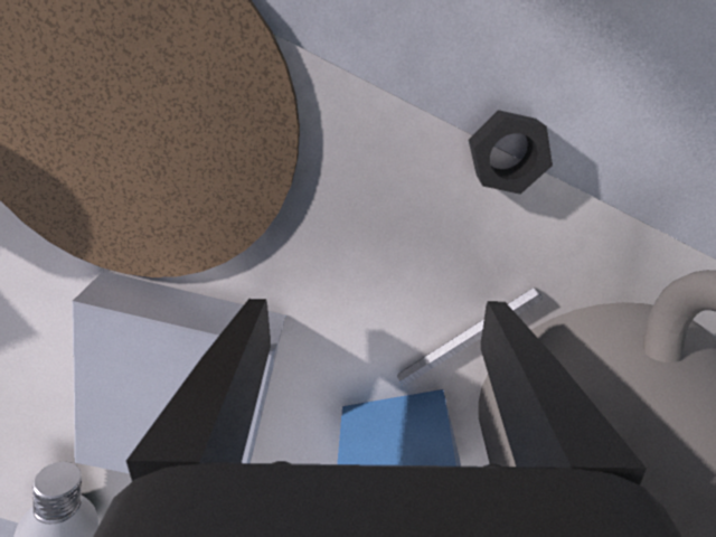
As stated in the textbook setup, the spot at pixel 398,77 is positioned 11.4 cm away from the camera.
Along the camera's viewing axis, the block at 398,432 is 14.5 cm out.
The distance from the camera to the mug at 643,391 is 11 cm.
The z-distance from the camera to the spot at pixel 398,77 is 11.4 cm.
